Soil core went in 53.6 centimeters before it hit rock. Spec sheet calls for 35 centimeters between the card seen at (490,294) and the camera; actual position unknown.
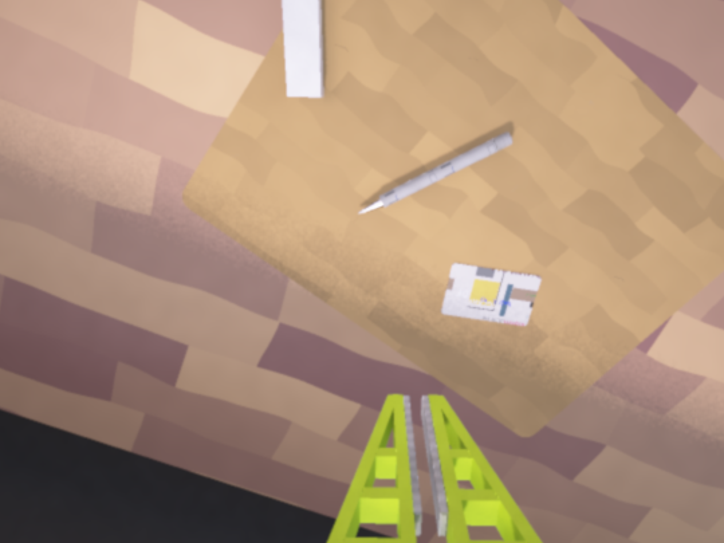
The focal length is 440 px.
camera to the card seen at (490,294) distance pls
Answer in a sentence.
The card seen at (490,294) sits 42.3 centimeters from the camera.

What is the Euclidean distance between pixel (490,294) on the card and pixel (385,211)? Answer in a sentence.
Taking depth into account, pixel (490,294) on the card and pixel (385,211) are 13 centimeters apart.

